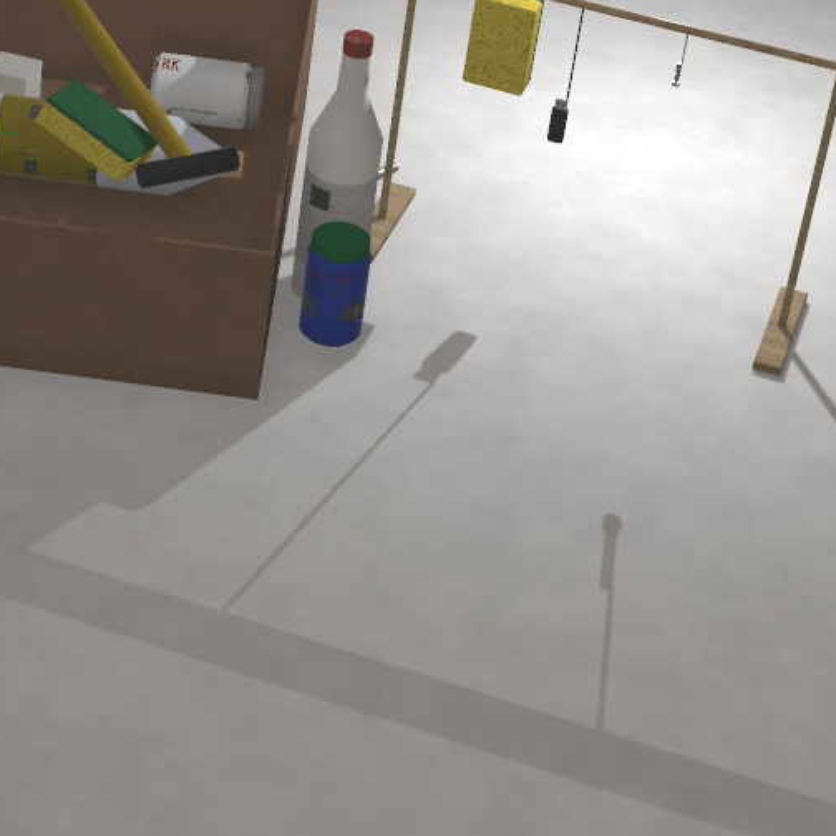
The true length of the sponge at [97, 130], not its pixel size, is 0.12 meters.
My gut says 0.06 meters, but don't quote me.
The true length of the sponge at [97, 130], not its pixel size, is 0.12 meters.
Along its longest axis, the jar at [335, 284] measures 0.13 meters.
